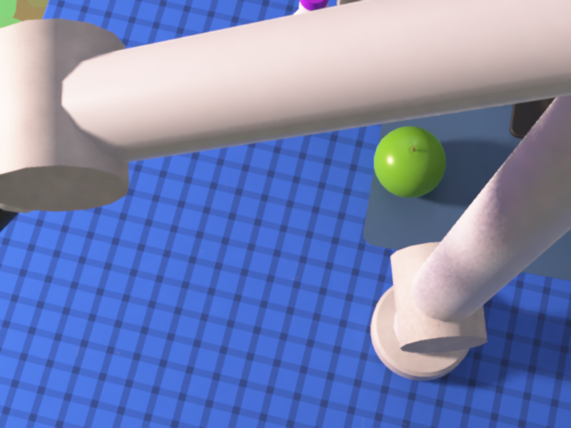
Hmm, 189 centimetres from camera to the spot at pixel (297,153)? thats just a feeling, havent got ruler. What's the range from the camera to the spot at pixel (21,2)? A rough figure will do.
Around 228 centimetres.
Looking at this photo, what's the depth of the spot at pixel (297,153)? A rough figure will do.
About 129 centimetres.
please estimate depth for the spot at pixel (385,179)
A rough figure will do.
123 centimetres, roughly.
